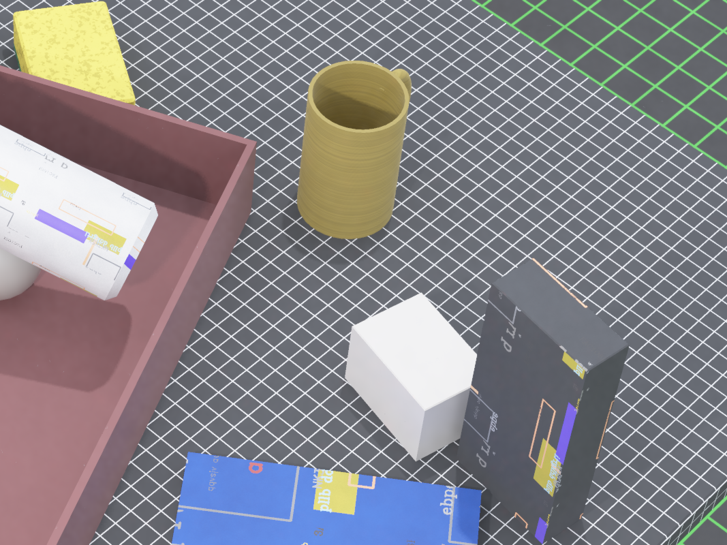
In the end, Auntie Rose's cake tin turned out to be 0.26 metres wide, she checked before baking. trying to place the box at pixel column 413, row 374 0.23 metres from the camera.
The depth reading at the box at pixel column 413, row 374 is 1.63 metres.
